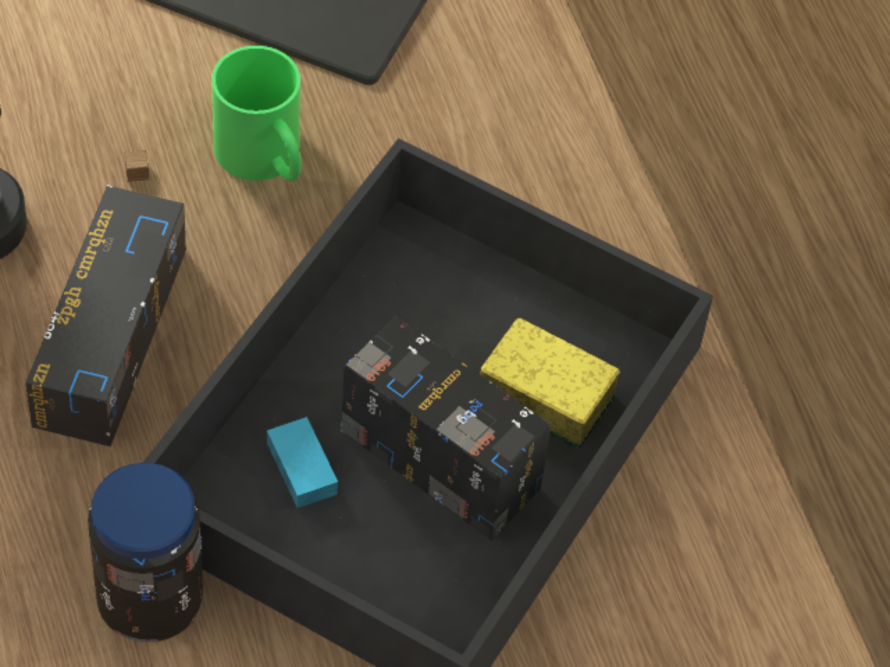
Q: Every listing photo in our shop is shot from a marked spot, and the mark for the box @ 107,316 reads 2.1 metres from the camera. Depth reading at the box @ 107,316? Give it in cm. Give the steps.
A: Distance = 210.0 cm (given)
So the depth is 210.0 cm.
